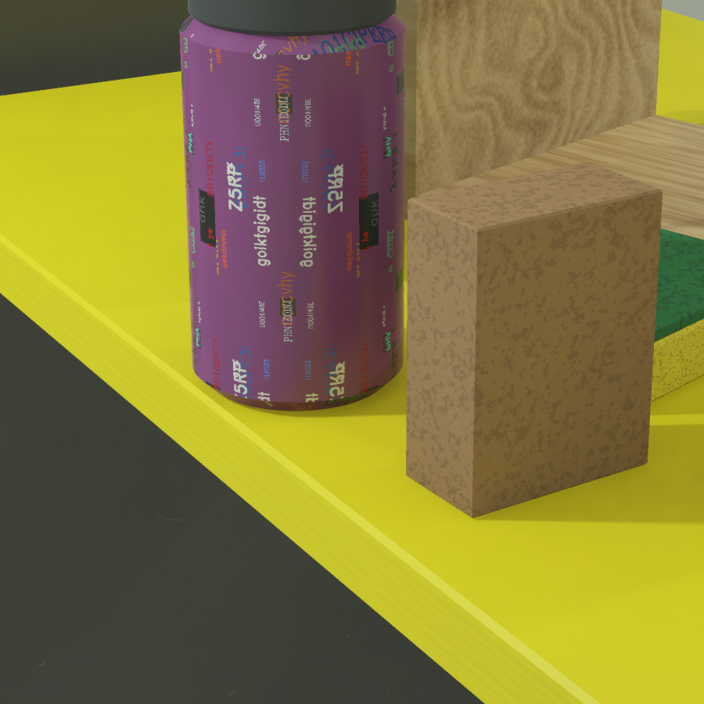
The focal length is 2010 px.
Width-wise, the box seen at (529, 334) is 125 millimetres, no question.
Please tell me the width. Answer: 125 millimetres
